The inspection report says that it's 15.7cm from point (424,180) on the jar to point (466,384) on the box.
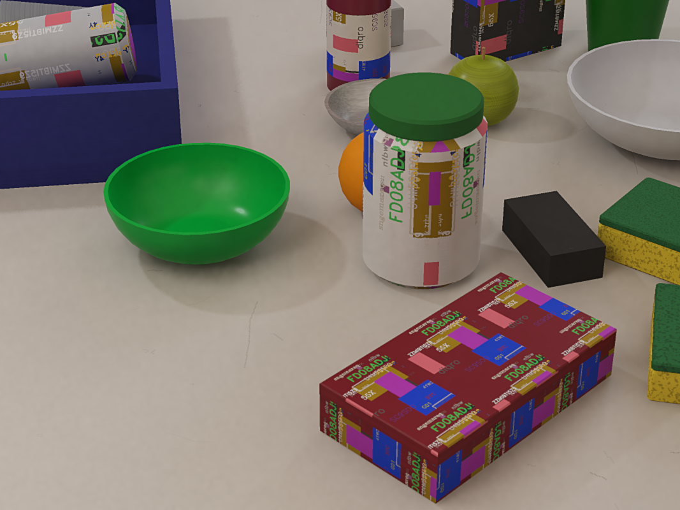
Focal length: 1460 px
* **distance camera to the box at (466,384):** 83.8cm
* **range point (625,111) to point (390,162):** 33.6cm
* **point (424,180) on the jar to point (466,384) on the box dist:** 15.7cm
